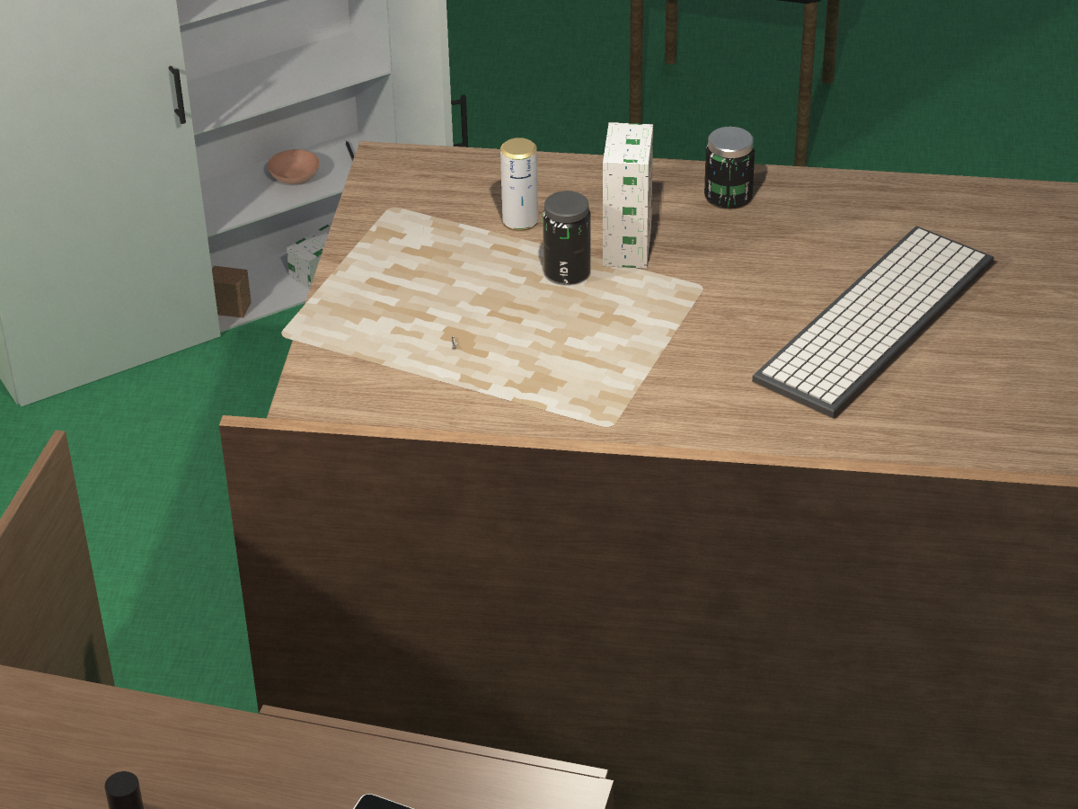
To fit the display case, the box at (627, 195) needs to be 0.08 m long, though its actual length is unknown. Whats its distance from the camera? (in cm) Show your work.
Actual size ≈ 20.6 cm
Edge pixels: (626, 266), (628, 123)
Apparent size = √((628 − 626)² + (266 − 123)²) = 143 px
Focal length ≈ 2330 px
Depth = focal length × actual size / apparent size = 2330 × 20.6 / 143 = 335.7 cm
